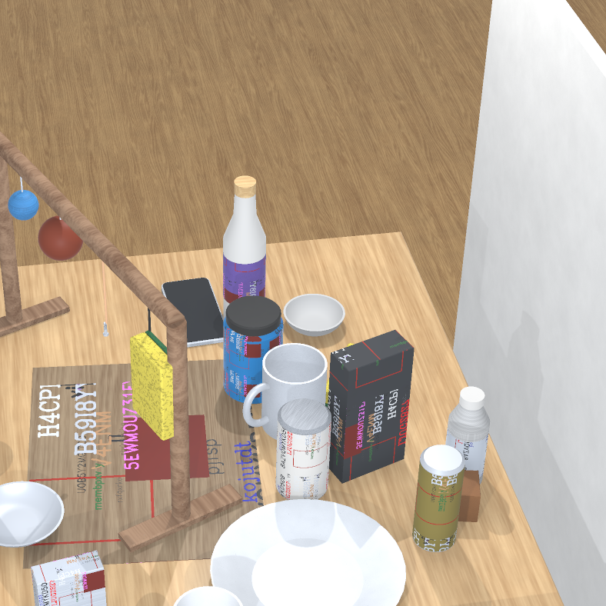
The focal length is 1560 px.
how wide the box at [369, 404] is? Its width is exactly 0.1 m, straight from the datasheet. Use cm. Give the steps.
Real size = 10.0 cm (from the question)
So the width is 10.0 cm.
